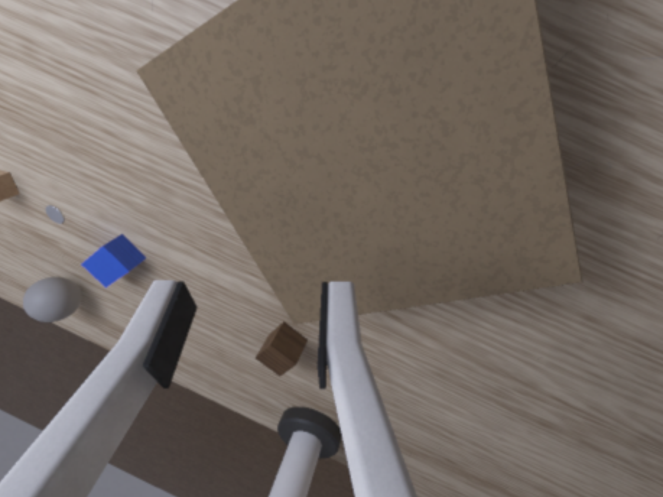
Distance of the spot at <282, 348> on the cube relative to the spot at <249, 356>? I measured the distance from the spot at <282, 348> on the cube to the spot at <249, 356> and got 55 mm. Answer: I get 55 mm.
